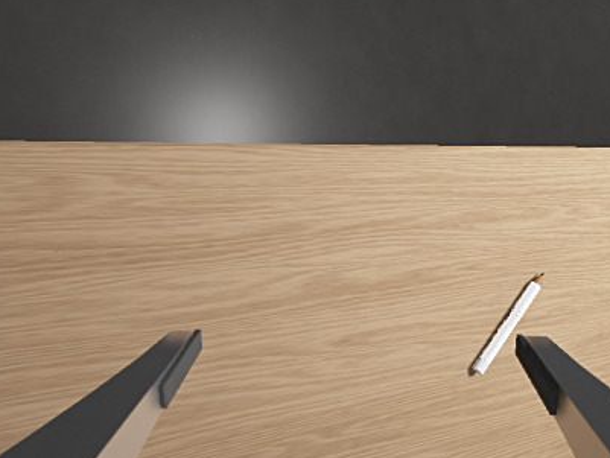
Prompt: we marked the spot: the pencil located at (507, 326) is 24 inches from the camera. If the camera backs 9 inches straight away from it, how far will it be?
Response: It works out to 33 inches.

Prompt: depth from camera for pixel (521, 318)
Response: The camera is 24.9 inches from pixel (521, 318).

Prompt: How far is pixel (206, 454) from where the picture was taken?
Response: 19.7 inches from the camera.

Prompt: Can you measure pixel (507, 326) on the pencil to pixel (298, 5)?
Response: I get 41.1 inches.

